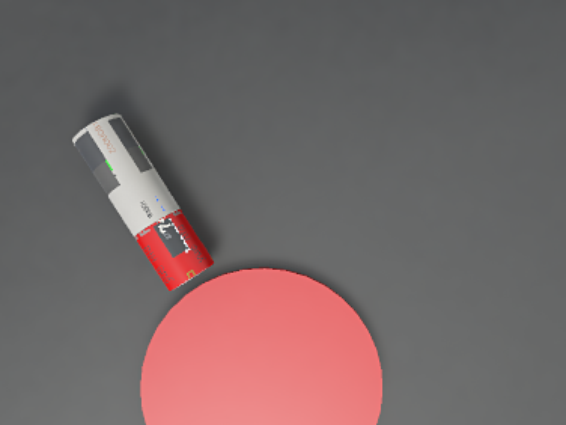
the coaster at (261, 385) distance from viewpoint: 26 centimeters
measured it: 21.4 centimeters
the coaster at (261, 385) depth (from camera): 21.4 centimeters
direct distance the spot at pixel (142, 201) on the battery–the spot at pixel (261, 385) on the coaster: 7.4 centimeters
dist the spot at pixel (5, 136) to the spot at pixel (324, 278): 11.8 centimeters
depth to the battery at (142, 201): 20 centimeters
